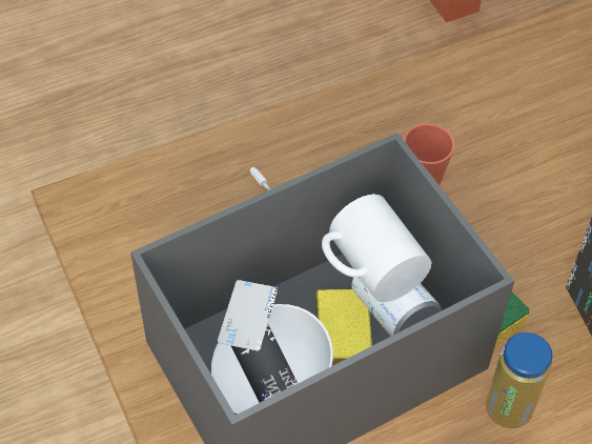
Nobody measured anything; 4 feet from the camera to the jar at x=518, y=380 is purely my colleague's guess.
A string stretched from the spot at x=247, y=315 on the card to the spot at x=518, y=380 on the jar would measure 1 foot.
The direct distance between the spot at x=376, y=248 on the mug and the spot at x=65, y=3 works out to 6 feet.
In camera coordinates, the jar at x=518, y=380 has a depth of 5 feet.
